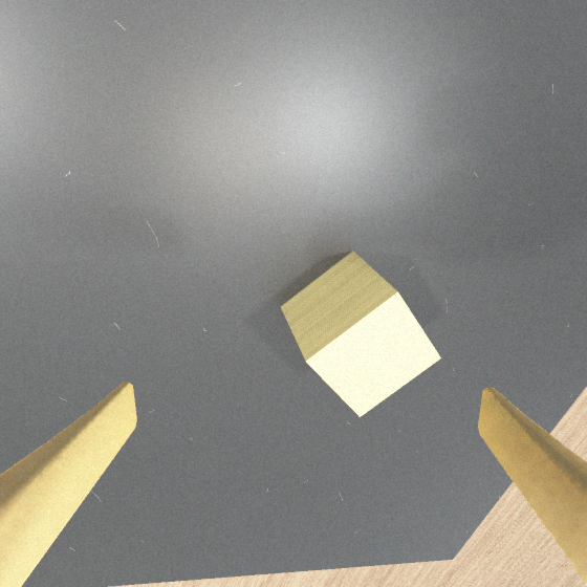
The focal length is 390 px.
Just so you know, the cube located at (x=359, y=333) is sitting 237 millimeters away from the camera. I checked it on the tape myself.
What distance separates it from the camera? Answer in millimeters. The cube located at (x=359, y=333) is at a depth of 237 mm.
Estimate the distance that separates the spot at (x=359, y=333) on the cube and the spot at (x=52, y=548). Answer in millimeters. The spot at (x=359, y=333) on the cube and the spot at (x=52, y=548) are 350 mm apart.
